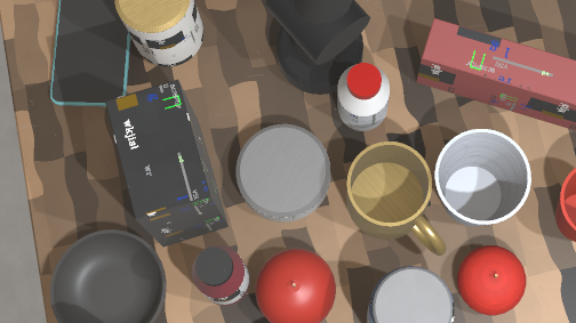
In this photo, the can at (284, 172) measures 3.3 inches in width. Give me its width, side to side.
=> 3.3 inches
